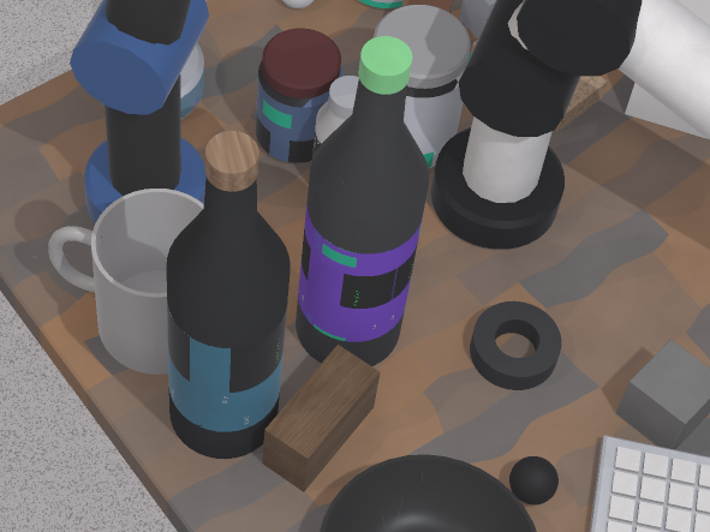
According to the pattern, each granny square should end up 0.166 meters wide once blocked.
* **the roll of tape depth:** 1.242 meters
